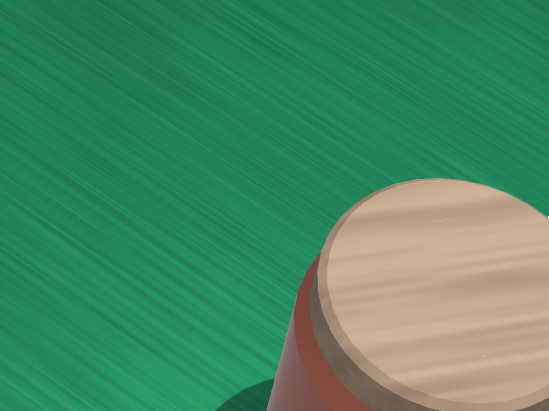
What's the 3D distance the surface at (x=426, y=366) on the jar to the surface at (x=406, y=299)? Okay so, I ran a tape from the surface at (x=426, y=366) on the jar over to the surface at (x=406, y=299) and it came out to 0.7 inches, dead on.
You said it's 0.7 inches.
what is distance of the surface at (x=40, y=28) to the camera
It's 23.6 inches away.
